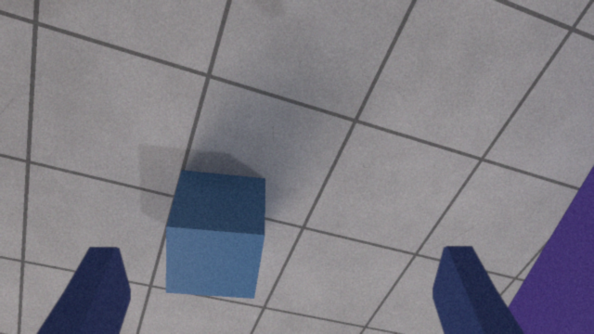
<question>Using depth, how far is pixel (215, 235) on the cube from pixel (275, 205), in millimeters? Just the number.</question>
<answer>39</answer>
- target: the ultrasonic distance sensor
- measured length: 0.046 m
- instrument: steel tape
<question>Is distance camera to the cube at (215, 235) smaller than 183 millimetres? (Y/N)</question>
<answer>Y</answer>
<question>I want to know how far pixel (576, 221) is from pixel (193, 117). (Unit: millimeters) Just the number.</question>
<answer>164</answer>
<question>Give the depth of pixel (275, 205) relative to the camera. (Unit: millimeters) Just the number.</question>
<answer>185</answer>
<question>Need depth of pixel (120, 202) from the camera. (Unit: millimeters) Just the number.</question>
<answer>180</answer>
